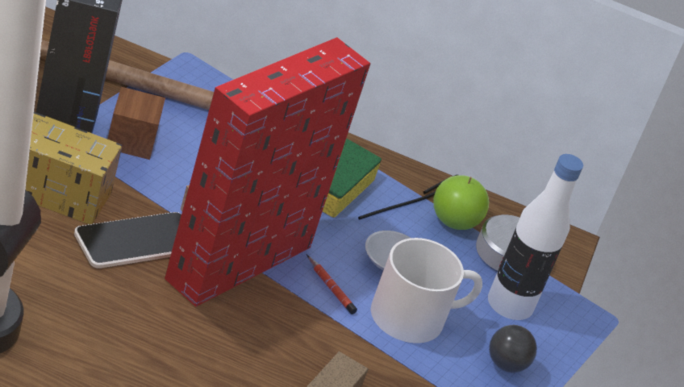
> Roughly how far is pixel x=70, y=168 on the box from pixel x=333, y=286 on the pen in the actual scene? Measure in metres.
About 0.34 metres.
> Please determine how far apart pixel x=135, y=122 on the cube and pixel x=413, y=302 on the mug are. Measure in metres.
About 0.43 metres.
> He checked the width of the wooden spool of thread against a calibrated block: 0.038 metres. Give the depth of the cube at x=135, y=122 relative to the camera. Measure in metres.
About 2.33 metres.
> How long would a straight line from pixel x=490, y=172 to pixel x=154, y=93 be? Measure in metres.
About 0.66 metres.
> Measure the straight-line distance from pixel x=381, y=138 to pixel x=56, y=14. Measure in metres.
About 0.82 metres.
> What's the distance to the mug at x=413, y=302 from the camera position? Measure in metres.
About 2.19 metres.
